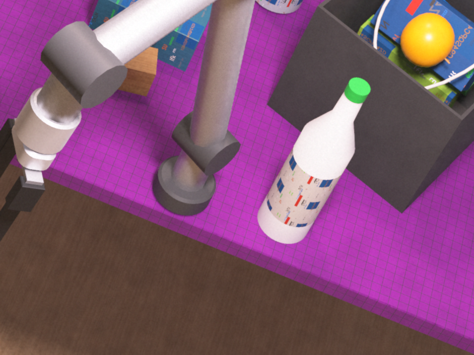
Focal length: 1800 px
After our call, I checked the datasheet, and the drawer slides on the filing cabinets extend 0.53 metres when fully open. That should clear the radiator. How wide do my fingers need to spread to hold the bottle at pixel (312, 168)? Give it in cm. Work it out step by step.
Depth ≈ 241.9 cm
Endpoints: (293, 145), (342, 172)
Size in the image = √((342 − 293)² + (172 − 145)²) = 56 px
Physical size = depth × size in the image / focal length = 241.9 × 56 / 1800 = 7.5 cm
